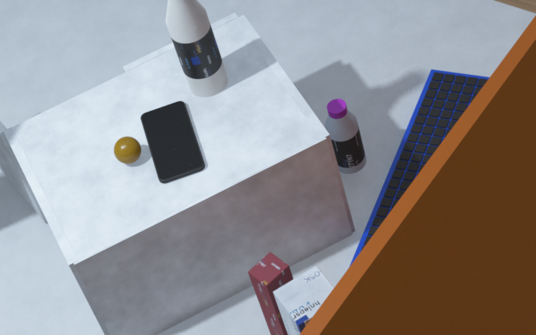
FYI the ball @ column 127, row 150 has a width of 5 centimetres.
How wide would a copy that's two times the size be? 10 centimetres
